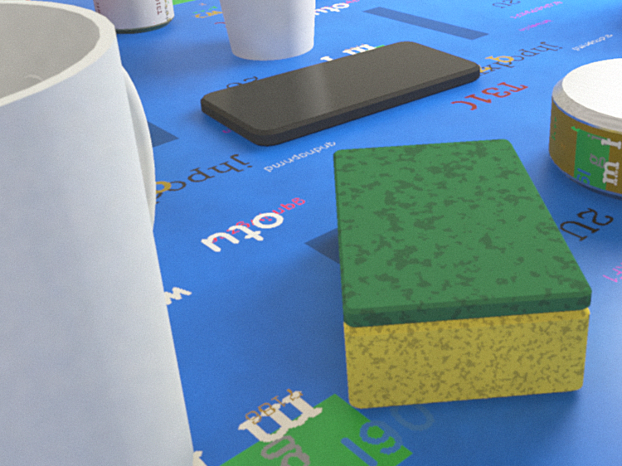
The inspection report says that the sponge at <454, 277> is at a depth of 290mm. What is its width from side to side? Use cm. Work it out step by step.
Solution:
Distance from the camera = 29.0 cm (given)
Endpoints: (341, 279), (577, 263)
Size in the image = sqrt((577 - 341)**2 + (279 - 263)**2) = 237 px
Focal length ~ 810 px
Real size = distance from the camera * size in the image / focal length = 29.0 * 237 / 810 = 8.5 cm
